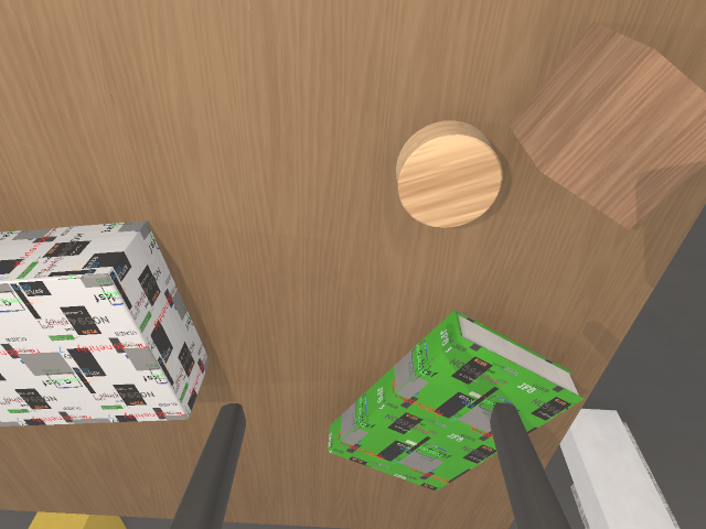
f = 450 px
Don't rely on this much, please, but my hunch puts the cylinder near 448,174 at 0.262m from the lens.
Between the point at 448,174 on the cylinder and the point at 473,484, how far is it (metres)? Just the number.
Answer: 0.366
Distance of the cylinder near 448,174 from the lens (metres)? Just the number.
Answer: 0.229
